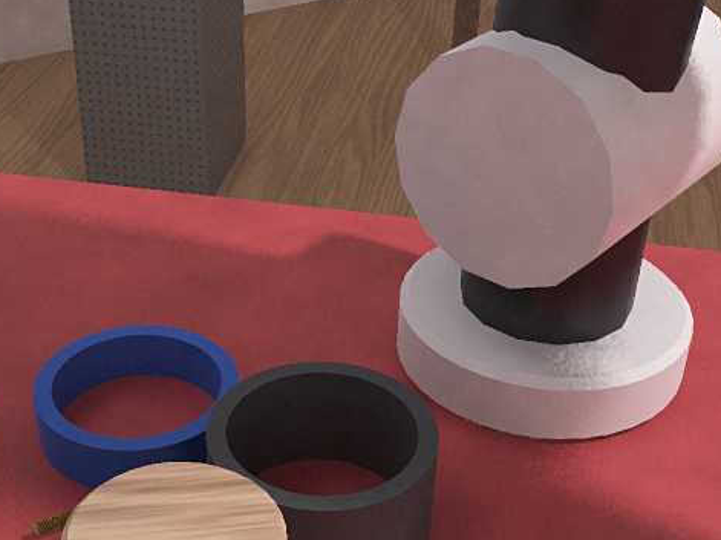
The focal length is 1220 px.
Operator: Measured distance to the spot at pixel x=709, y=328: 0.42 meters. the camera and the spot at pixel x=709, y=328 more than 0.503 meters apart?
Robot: No
